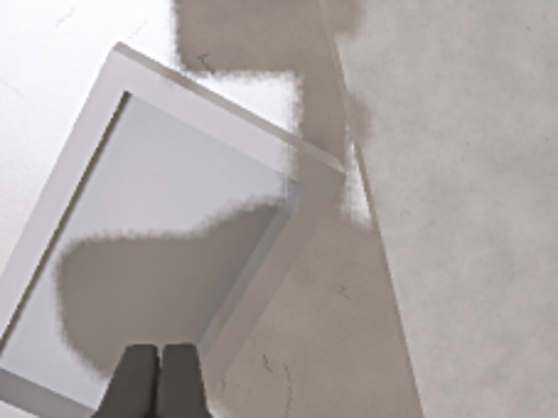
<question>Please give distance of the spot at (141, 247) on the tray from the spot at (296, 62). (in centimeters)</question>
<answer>6.3 cm.</answer>
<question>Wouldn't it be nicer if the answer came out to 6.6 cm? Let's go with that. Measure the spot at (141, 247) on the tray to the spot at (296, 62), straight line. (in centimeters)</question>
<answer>6.3 cm.</answer>
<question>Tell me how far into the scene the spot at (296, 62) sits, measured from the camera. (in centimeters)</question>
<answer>19.4 cm.</answer>
